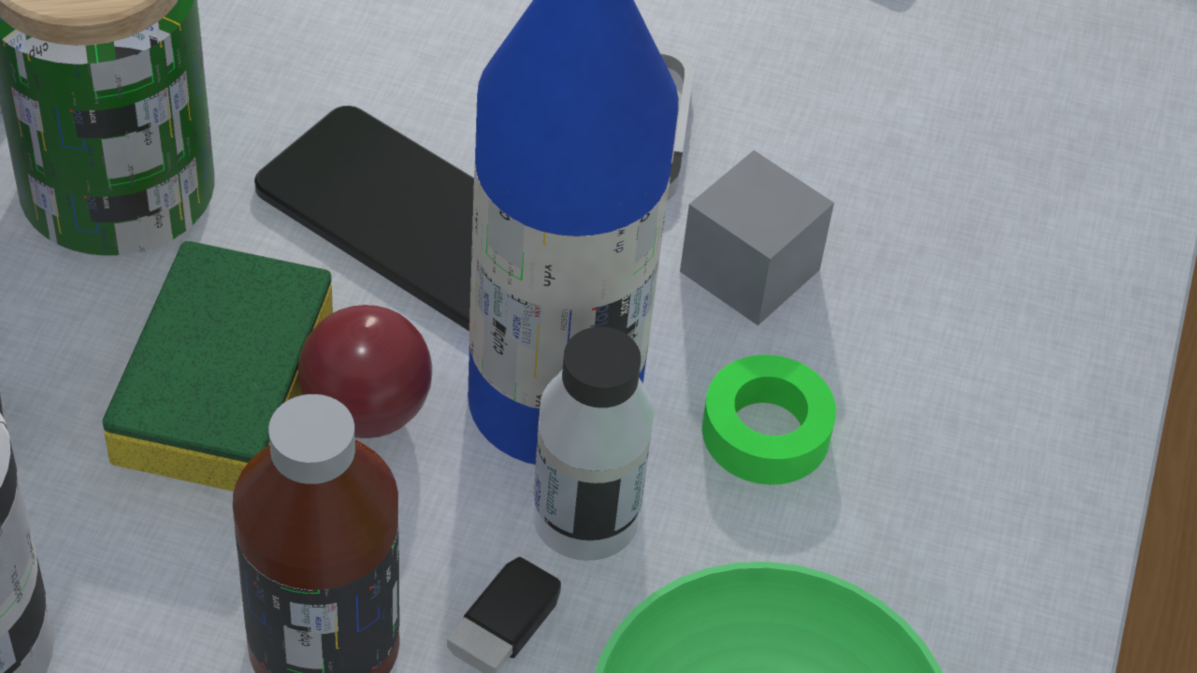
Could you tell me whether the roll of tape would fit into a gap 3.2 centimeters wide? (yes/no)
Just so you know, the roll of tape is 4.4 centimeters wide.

No

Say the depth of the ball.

75.3 centimeters

